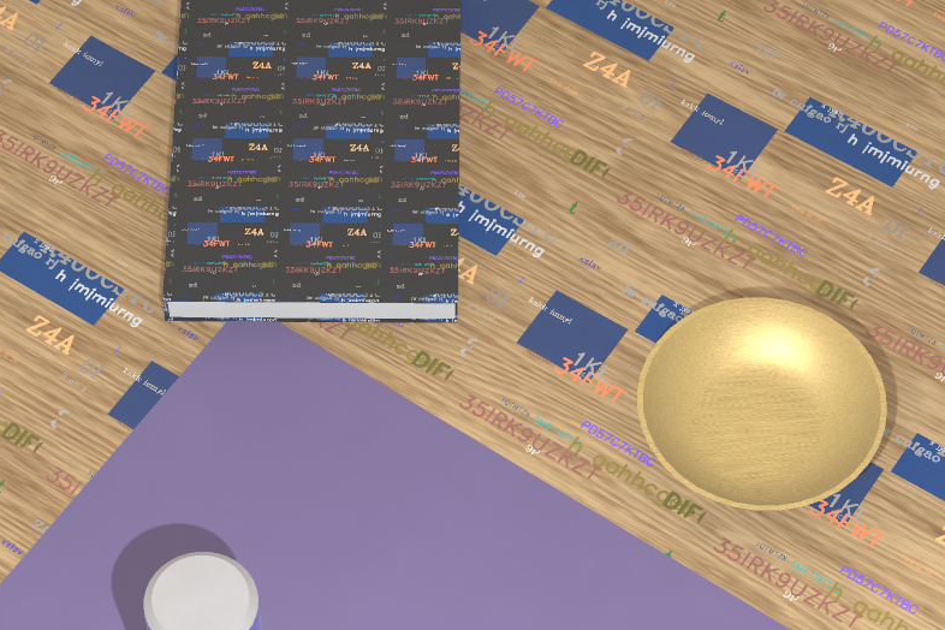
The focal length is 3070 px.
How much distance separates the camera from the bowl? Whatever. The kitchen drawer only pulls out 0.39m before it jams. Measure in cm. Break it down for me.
Actual size ≈ 12.6 cm
Endpoints: (637, 403), (885, 403)
Size in the image = 885 − 637 = 248 px
Depth = focal length × actual size / size in the image = 3070 × 12.6 / 248 = 156.0 cm
